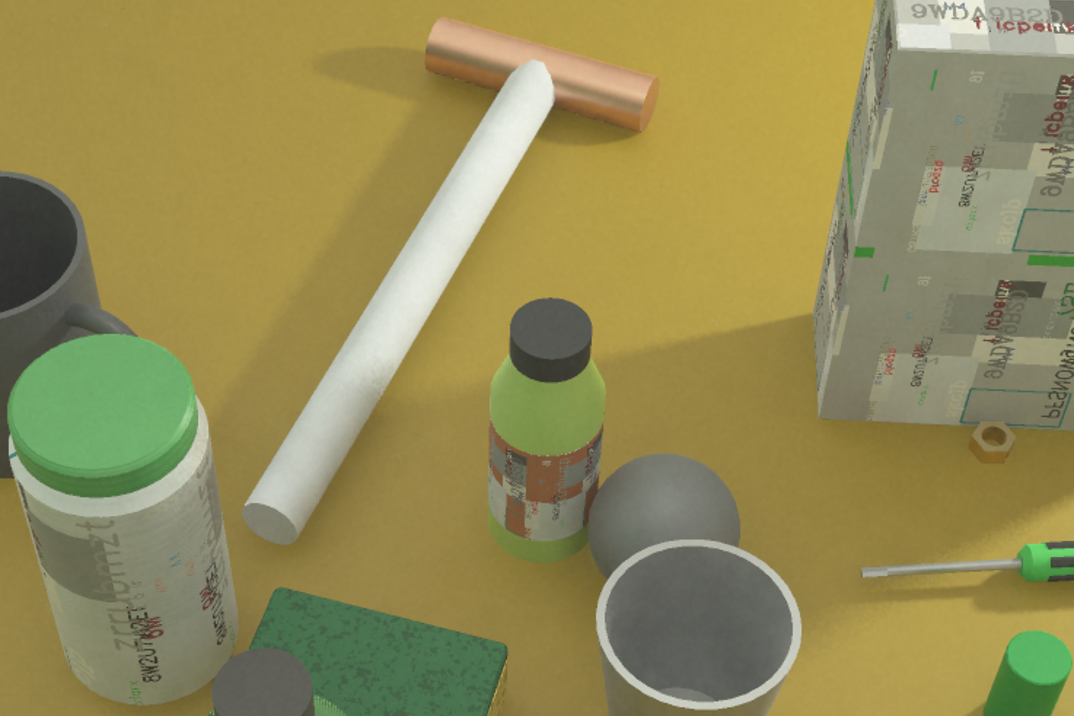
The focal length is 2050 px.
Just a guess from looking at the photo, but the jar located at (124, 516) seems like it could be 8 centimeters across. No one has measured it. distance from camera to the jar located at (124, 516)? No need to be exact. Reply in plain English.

Close to 69 centimeters.

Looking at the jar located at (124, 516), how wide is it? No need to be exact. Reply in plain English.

Maybe 7 centimeters.

